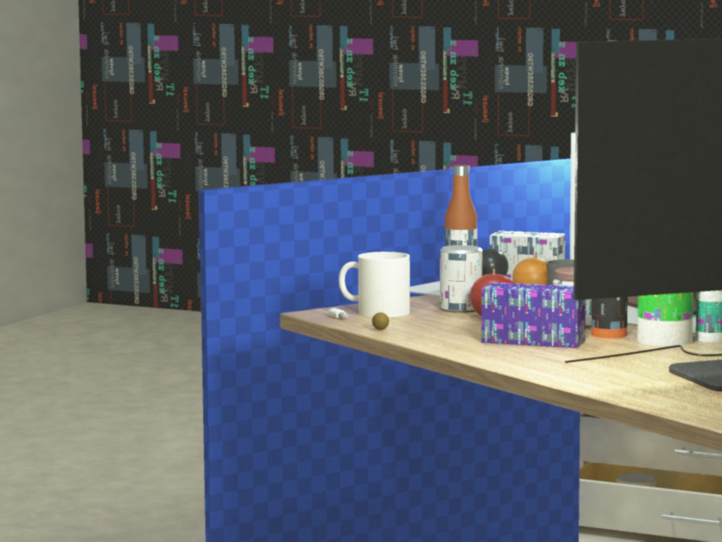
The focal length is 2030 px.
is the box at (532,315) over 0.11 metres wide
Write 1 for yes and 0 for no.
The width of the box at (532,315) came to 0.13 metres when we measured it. 1
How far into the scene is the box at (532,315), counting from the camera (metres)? 4.33 metres.
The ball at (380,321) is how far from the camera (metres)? That's 4.52 metres.
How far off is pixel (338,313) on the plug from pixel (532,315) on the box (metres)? It comes to 0.54 metres.
